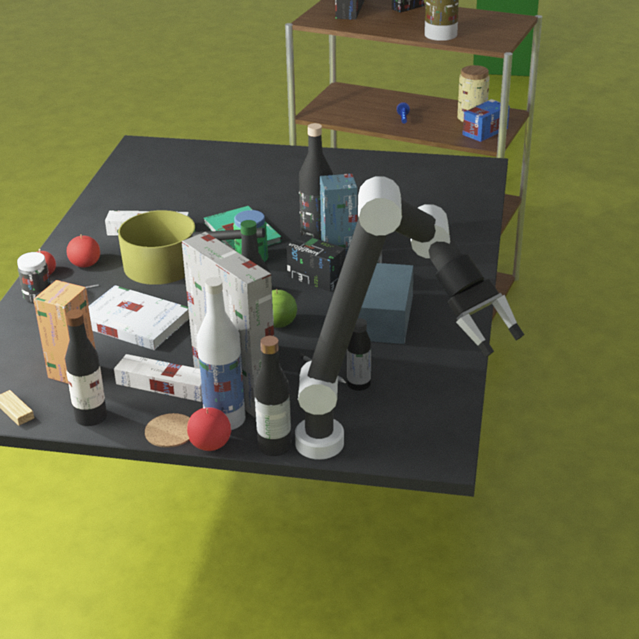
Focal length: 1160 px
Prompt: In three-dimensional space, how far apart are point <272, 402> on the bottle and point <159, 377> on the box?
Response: Roughly 1 ft.

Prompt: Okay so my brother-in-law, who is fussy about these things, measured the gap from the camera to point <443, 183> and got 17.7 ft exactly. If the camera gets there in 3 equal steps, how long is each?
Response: That would be 5.9 ft.

